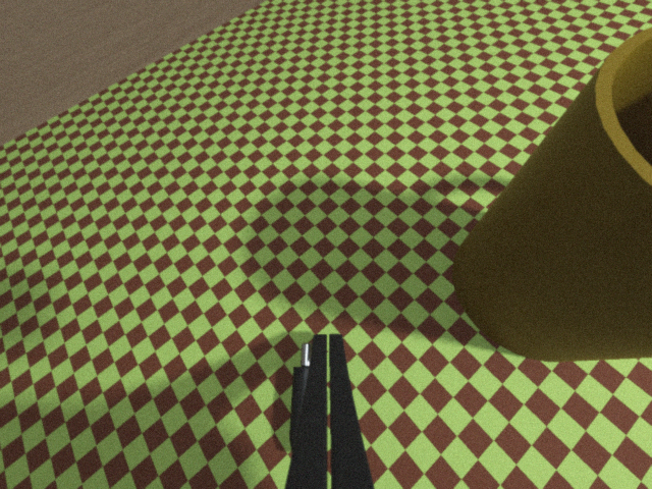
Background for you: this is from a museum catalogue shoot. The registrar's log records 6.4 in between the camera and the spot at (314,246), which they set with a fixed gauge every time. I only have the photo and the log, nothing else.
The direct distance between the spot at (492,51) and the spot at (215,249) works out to 10.6 in.
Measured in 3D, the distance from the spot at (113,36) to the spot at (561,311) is 109.7 in.
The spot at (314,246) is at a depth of 6.4 in.
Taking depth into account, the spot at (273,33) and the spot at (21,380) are 13.3 in apart.
